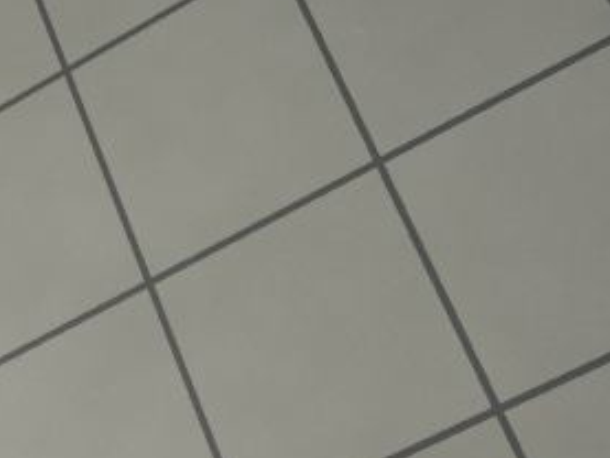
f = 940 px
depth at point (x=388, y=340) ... 13.7 cm.
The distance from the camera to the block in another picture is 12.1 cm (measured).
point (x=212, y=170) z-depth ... 15.1 cm.
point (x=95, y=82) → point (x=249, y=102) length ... 2.8 cm.
